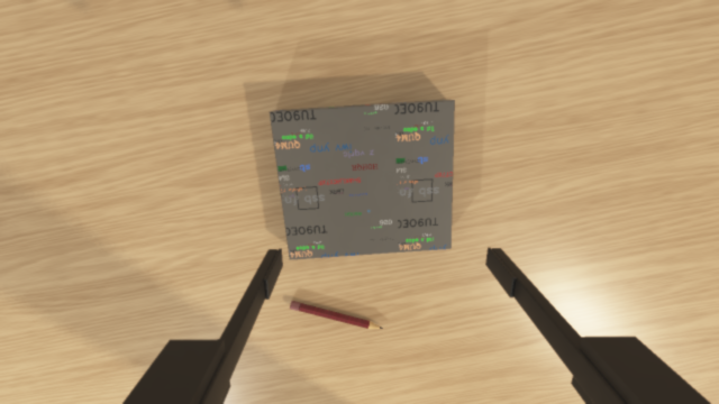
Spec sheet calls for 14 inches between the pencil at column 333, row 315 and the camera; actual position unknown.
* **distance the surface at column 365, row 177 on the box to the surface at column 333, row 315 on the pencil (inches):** 5.5
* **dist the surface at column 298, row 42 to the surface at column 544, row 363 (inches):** 15.1
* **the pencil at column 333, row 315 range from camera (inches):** 12.7
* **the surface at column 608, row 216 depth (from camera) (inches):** 12.1
